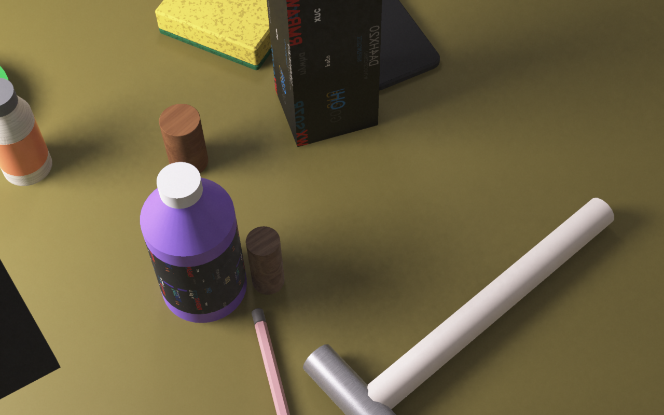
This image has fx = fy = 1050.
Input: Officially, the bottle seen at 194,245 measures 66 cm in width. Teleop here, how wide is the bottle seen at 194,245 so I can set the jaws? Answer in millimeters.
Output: About 66 mm, going by the photo. Is 66 cm a typo?
